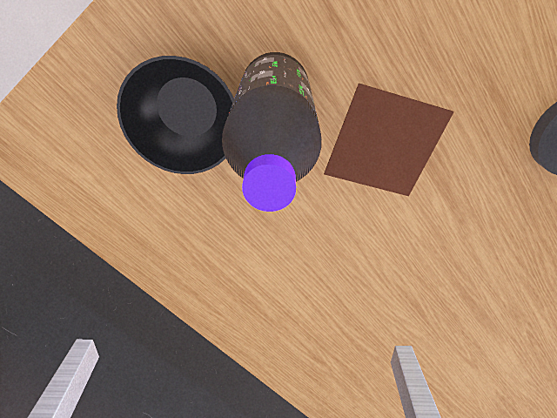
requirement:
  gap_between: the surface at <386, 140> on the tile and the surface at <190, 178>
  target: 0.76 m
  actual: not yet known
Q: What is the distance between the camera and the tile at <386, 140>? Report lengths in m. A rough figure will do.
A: 0.42 m
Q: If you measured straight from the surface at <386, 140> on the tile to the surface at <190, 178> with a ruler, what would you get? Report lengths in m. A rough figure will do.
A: 0.23 m
